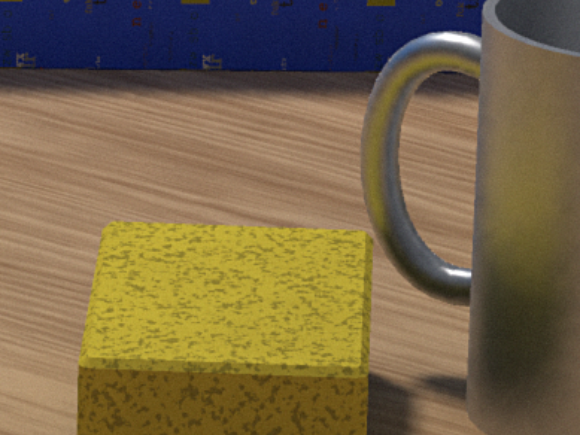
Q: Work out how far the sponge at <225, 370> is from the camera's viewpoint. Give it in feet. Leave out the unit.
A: 4.3
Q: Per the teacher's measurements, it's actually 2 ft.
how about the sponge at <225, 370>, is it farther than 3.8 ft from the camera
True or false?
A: False.
